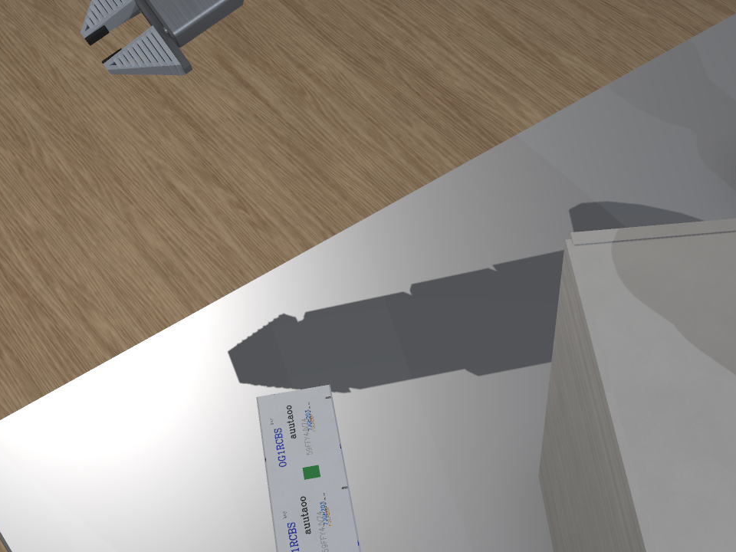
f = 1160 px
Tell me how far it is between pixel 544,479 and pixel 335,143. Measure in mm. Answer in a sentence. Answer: It's about 1381 mm.
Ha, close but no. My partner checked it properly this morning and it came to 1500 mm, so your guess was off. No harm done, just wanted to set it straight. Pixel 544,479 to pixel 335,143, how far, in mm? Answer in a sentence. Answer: It's 1500 mm.
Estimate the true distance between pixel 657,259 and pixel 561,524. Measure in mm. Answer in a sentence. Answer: I get 205 mm.
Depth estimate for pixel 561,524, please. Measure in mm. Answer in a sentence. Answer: It's 743 mm away.
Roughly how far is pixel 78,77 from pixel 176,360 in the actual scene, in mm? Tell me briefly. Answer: 1630 mm
